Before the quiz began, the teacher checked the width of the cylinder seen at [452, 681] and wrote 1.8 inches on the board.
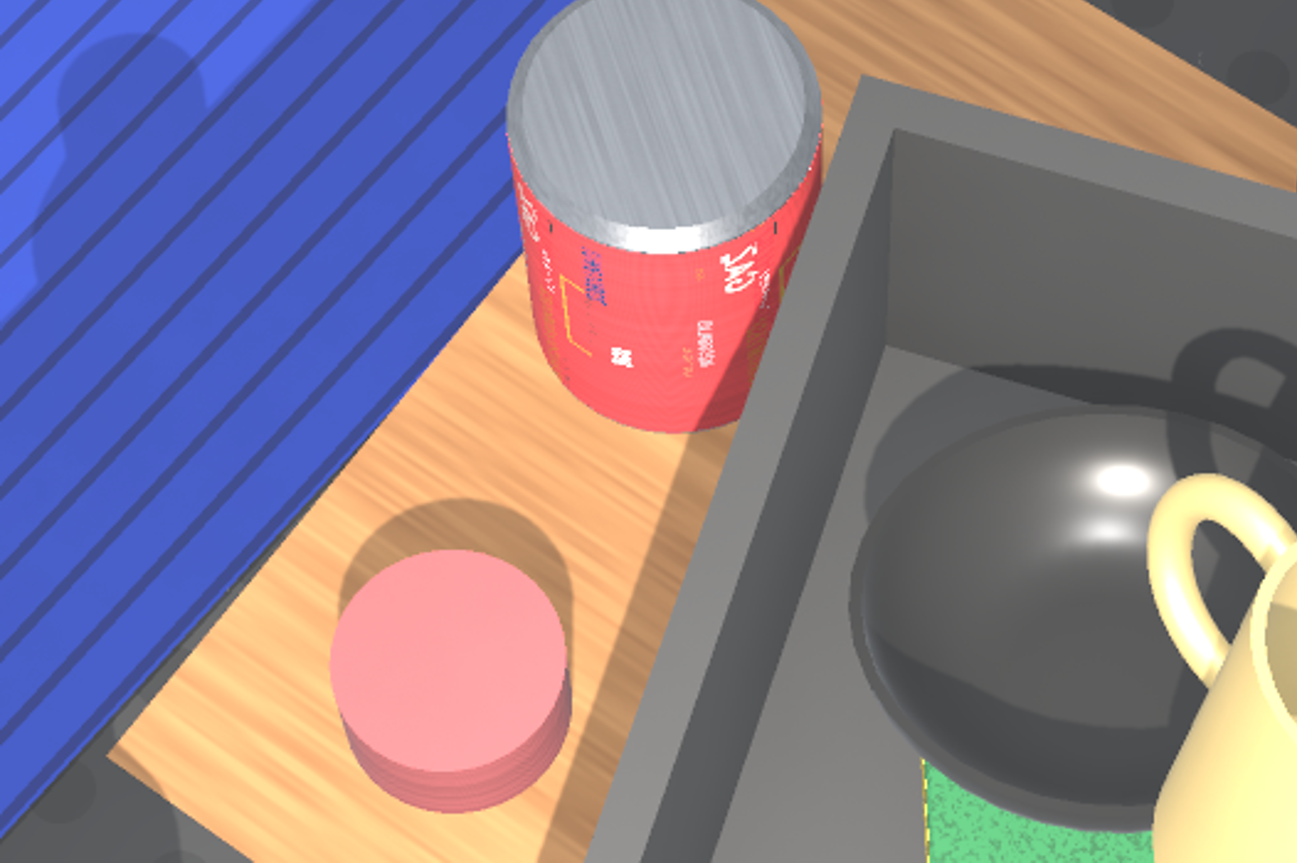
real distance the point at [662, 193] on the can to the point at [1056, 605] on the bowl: 4.6 inches
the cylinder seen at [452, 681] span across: 1.8 inches
